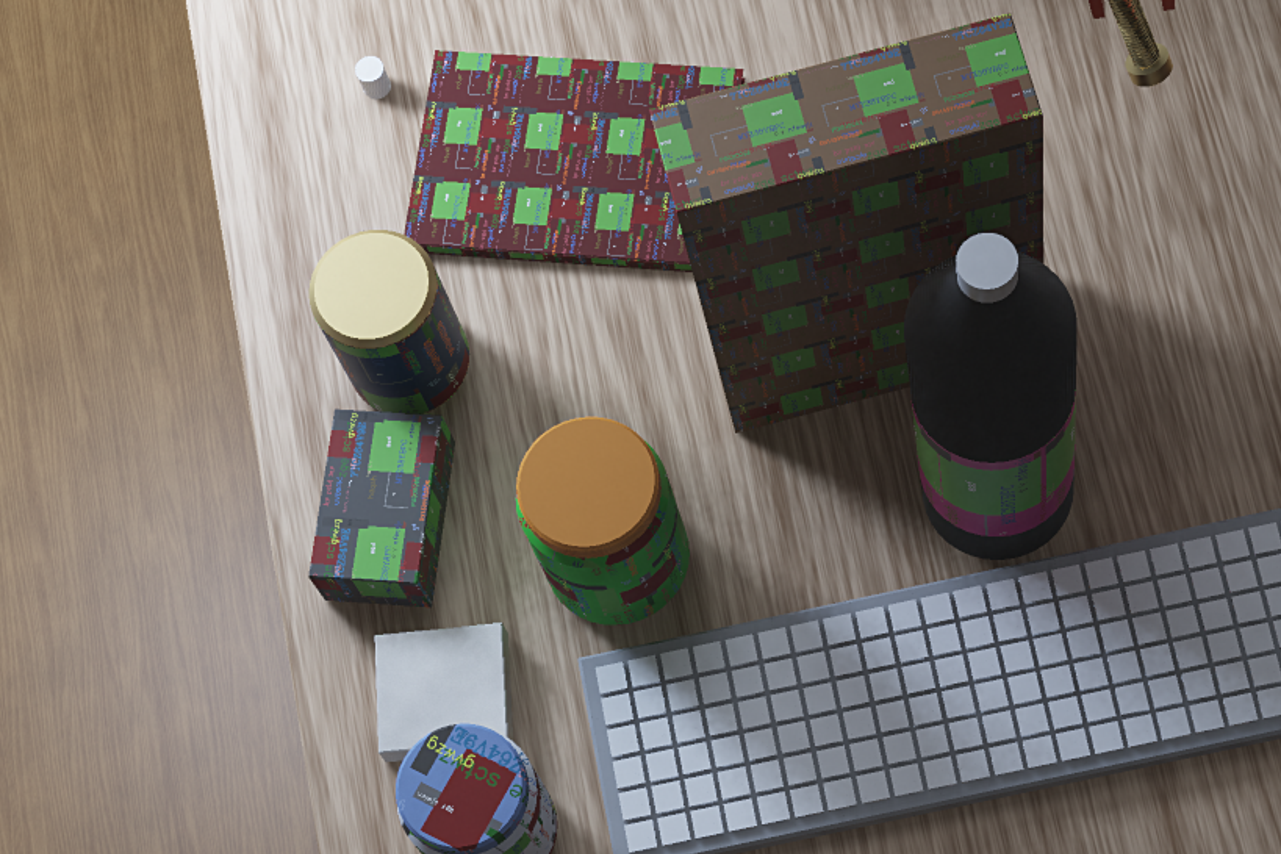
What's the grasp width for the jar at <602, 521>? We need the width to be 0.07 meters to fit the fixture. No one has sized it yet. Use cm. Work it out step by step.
Distance ~ 164.4 cm
Endpoints: (536, 553), (670, 488)
Apparent size = sqrt((670 - 536)**2 + (553 - 488)**2) = 149 px
Focal length ~ 3000 px
Actual size = distance * apparent size / focal length = 164.4 * 149 / 3000 = 8.2 cm
